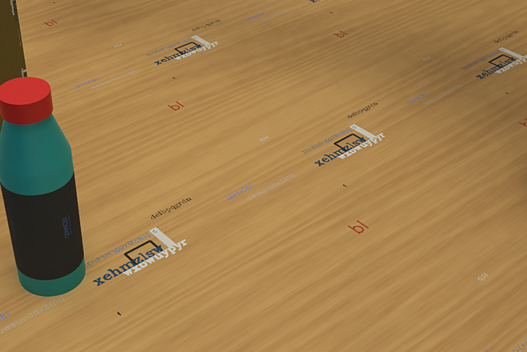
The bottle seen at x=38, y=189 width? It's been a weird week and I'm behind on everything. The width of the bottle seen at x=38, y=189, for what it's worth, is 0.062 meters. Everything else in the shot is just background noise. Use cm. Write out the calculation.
True span: about 6.2 cm (as stated)
No estimate is needed, so the answer is 6.2 cm.
